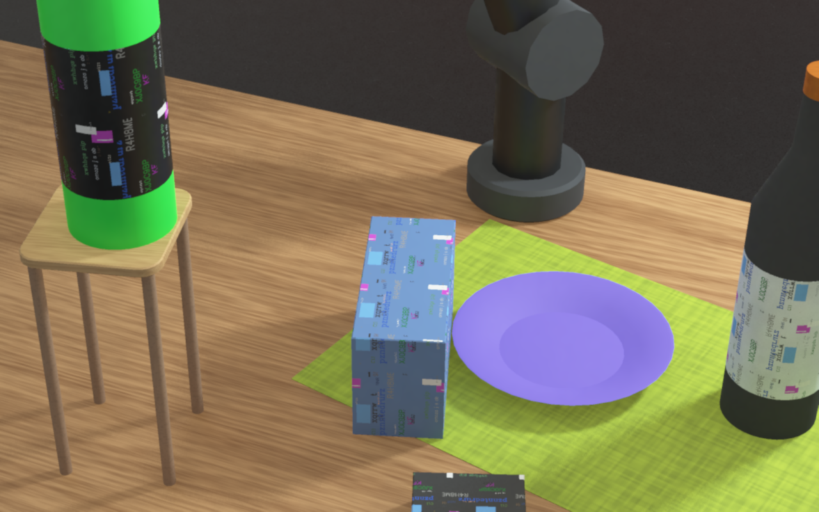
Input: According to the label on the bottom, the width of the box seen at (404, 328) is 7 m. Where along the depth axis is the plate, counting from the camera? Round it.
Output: 129 cm.
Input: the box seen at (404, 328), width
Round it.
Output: That 7 m doesn't fit this picture. I'd estimate 7 cm.
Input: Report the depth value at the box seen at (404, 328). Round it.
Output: 115 cm.
